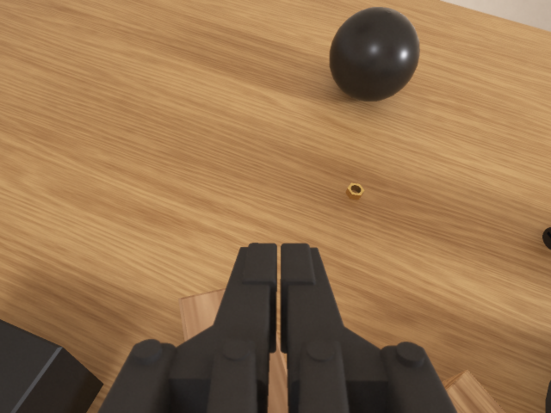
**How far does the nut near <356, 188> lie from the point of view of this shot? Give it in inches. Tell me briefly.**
9.4 inches.

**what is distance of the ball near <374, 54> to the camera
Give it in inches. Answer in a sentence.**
The depth is 9.9 inches.

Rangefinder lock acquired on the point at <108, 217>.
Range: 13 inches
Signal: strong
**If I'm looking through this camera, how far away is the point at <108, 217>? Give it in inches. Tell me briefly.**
13 inches, going by the figure you gave.

